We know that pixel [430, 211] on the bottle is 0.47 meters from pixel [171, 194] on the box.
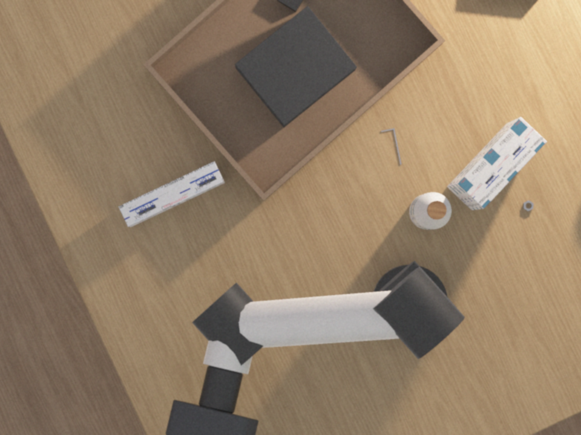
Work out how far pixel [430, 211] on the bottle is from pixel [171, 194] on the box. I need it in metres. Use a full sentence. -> Going straight from pixel [430, 211] on the bottle to pixel [171, 194] on the box covers 0.47 meters.
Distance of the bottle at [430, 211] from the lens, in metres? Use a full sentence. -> The bottle at [430, 211] is at a depth of 3.93 meters.
